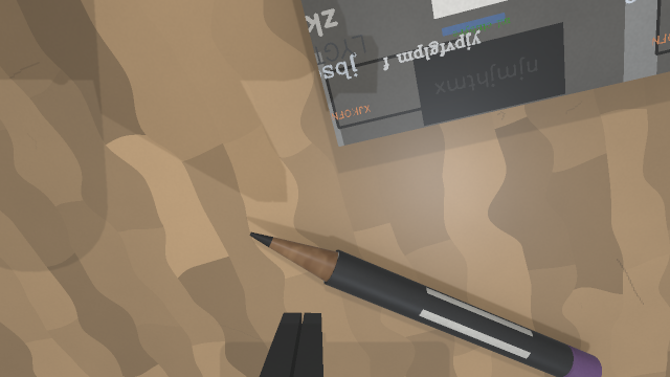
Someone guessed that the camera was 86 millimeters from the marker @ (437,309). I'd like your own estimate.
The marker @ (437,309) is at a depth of 143 millimeters.
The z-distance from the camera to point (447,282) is 152 millimeters.
